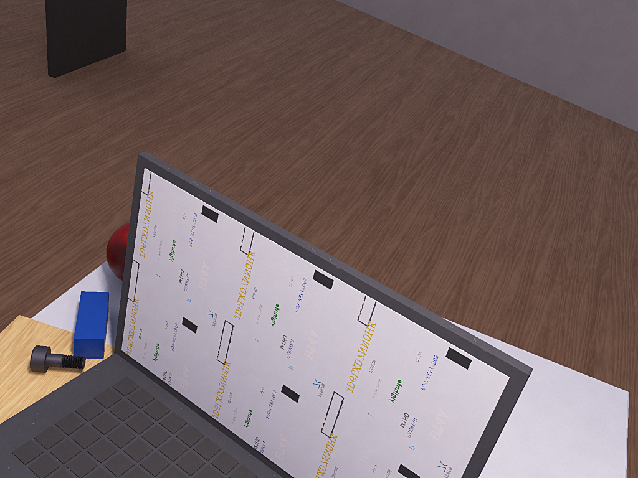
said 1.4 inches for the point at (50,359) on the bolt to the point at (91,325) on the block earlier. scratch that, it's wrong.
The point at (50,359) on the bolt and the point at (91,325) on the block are 1.9 inches apart.
